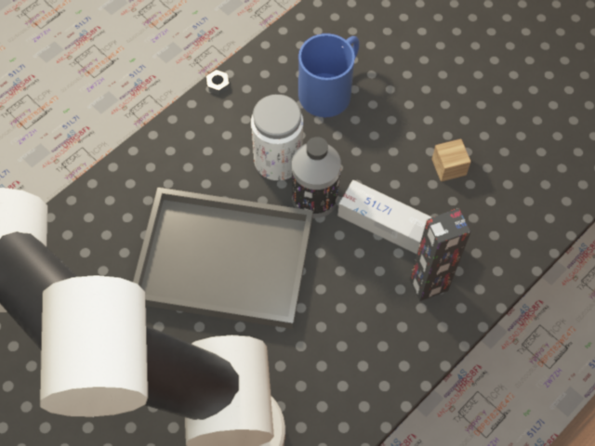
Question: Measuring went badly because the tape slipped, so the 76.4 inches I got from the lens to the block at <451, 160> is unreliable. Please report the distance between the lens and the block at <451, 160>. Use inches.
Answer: approximately 56.9 inches

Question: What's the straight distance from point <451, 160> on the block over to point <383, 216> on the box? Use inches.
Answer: approximately 5.6 inches

